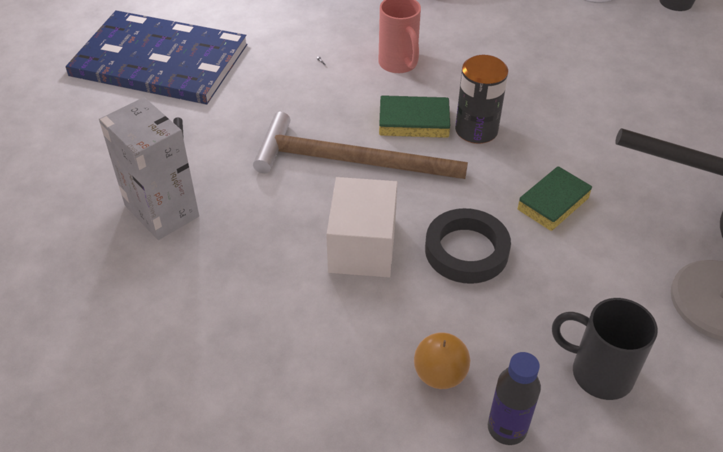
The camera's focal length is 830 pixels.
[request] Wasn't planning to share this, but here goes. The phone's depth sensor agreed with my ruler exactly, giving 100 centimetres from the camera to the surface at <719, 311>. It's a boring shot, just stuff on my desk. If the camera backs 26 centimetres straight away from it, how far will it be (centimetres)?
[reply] 126 centimetres
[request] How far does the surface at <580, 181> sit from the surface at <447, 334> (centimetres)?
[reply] 34 centimetres
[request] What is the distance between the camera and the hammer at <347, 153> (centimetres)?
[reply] 118 centimetres
